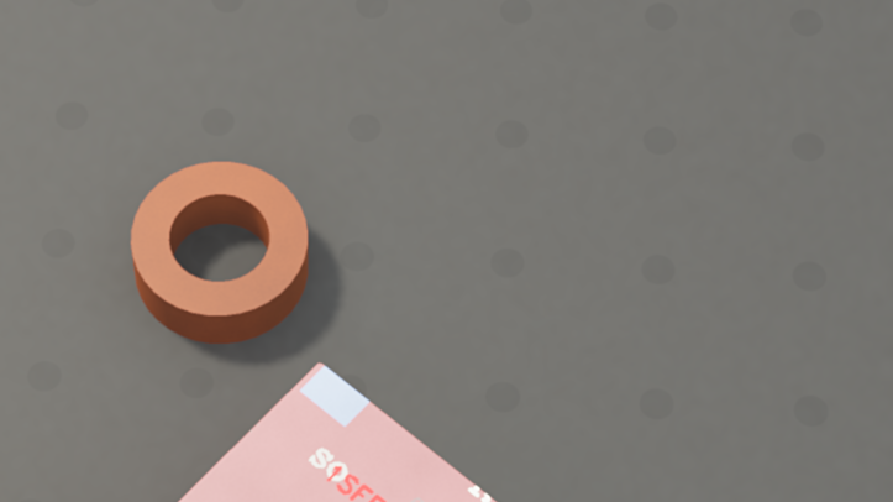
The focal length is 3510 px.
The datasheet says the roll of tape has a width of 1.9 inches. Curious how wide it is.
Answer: 1.9 inches
